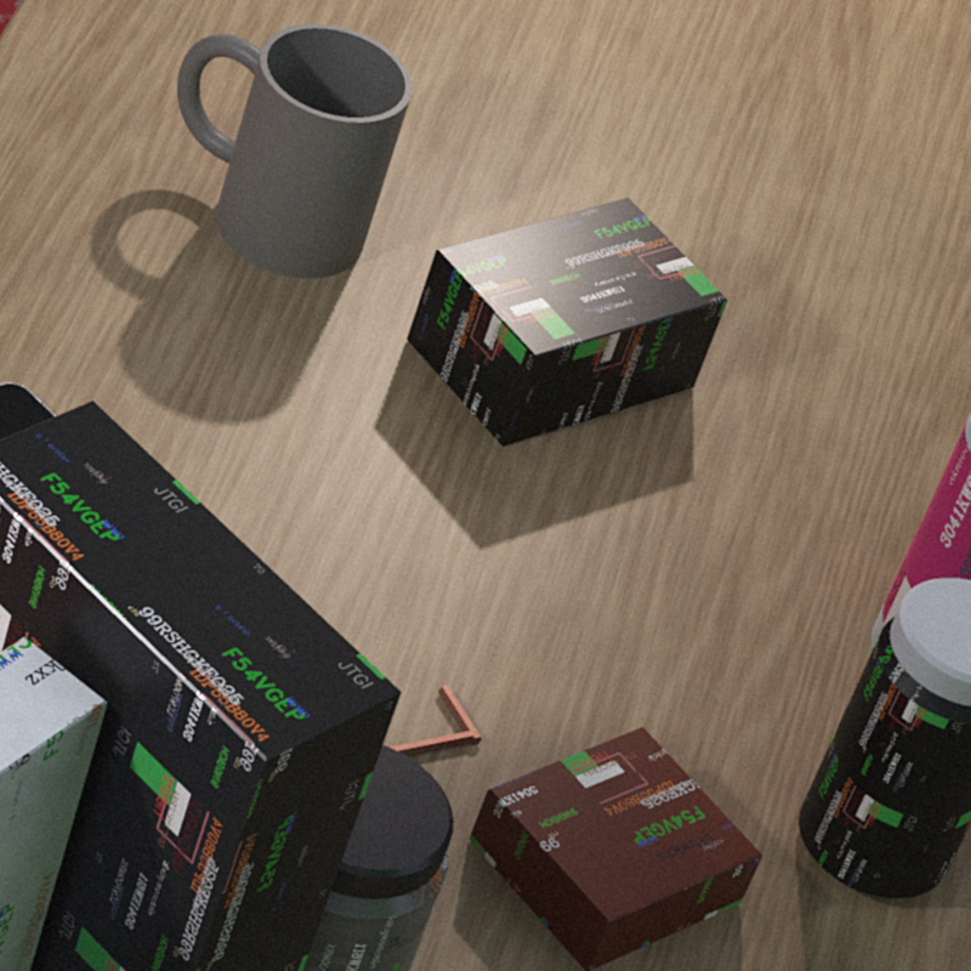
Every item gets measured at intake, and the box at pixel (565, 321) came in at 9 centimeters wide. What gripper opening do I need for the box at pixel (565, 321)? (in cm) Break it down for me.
Actual span ≈ 9.0 cm (your figure)
So the width is 9.0 cm.
